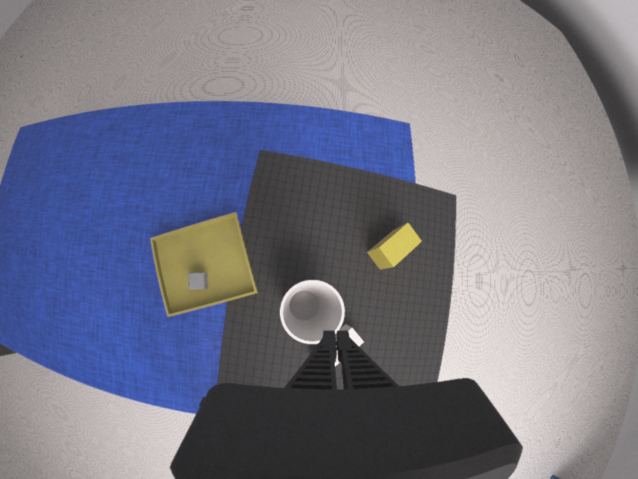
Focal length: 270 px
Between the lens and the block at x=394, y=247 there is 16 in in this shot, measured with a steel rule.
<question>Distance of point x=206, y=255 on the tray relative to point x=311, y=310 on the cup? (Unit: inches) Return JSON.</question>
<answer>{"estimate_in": 7.7}</answer>
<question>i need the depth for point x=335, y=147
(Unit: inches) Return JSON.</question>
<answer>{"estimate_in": 19.2}</answer>
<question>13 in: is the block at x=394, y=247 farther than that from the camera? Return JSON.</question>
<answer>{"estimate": true}</answer>
